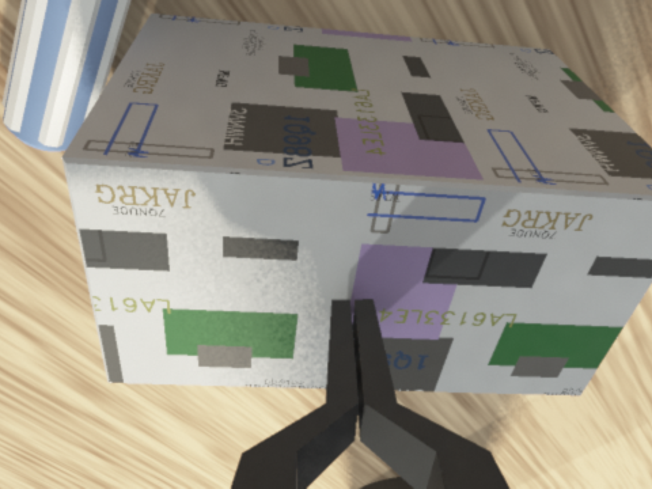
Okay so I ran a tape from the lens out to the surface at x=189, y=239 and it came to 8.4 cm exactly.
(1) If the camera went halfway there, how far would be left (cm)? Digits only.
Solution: 4.2
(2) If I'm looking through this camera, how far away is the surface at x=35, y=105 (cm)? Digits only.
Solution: 11.8
